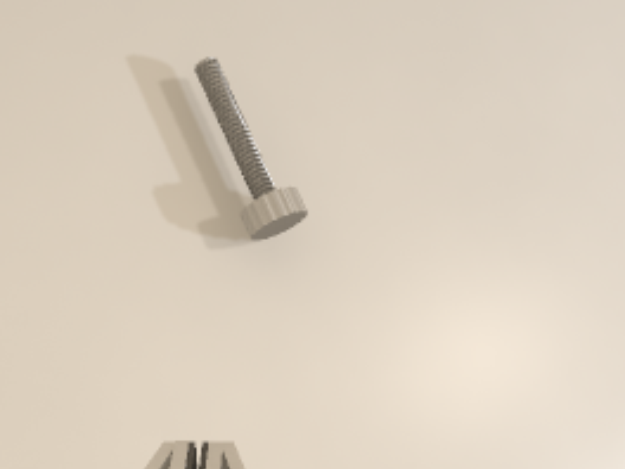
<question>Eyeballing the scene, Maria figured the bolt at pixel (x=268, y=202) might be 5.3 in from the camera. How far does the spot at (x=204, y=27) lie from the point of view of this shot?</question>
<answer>approx. 8.8 in</answer>
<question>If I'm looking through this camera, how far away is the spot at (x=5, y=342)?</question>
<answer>approx. 6.4 in</answer>
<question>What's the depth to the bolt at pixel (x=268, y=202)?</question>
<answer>approx. 7.4 in</answer>
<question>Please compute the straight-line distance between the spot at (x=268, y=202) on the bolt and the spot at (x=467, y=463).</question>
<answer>approx. 4.2 in</answer>
